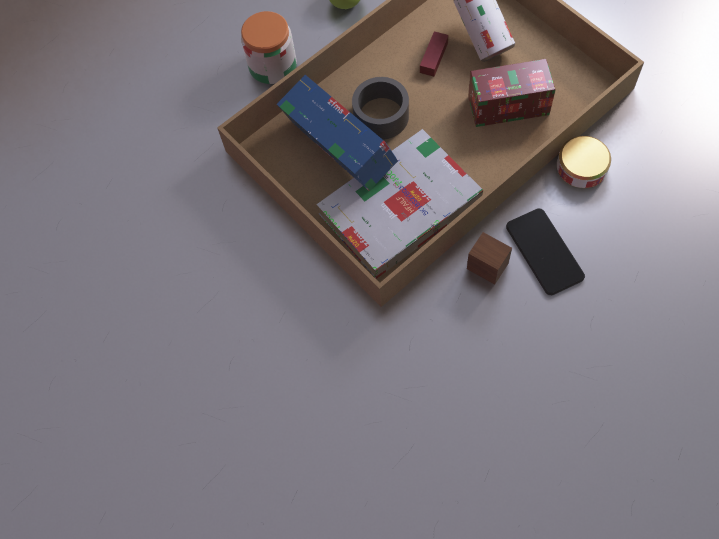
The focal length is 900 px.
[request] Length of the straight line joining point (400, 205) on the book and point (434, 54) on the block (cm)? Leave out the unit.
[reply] 32
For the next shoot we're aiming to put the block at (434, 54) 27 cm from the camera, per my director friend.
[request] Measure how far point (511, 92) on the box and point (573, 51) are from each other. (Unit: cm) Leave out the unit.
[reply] 20
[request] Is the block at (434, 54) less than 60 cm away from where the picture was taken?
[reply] No
